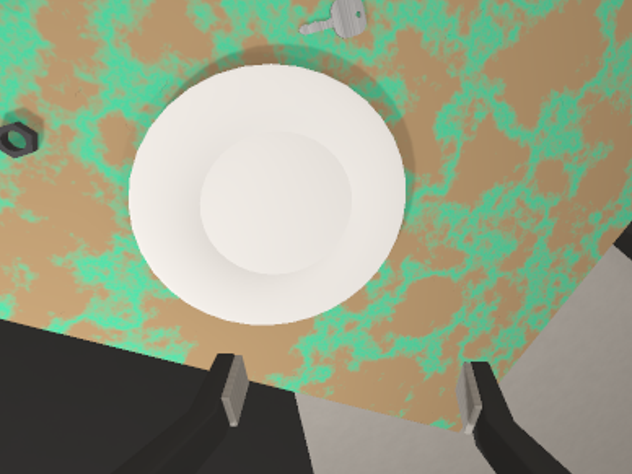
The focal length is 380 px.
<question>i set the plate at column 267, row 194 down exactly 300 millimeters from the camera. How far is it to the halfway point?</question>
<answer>150 millimeters.</answer>
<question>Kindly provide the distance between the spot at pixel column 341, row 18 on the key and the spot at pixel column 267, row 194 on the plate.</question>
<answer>135 millimeters.</answer>
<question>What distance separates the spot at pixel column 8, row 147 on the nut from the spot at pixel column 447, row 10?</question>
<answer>307 millimeters.</answer>
